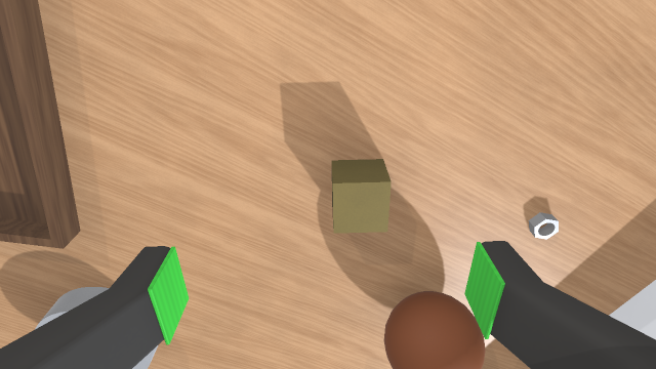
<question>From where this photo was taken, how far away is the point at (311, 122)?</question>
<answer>About 17.8 centimeters</answer>
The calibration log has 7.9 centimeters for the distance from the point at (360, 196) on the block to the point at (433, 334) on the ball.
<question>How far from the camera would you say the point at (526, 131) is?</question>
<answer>About 16.7 centimeters</answer>
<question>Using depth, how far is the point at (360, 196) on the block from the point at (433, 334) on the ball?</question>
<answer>7.9 centimeters</answer>
